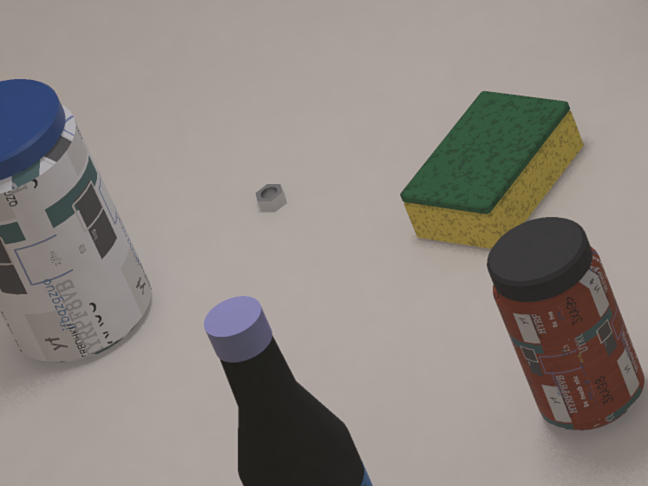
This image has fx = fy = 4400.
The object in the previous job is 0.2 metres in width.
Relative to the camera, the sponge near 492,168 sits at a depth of 2.53 metres.
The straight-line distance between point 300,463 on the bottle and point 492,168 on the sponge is 0.39 metres.
